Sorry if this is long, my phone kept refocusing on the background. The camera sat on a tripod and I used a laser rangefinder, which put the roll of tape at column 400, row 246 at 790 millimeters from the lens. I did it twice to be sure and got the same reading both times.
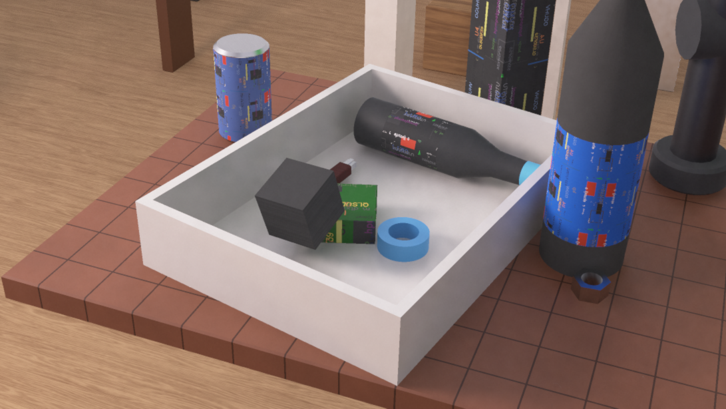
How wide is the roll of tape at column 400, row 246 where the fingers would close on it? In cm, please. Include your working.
Depth = 79.0 cm (from the question)
Edge pixels: (377, 239), (428, 239)
Apparent size = 428 - 377 = 51 px
Focal length ≈ 930 px
Actual size = depth * apparent size / focal length = 79.0 * 51 / 930 = 4.3 cm
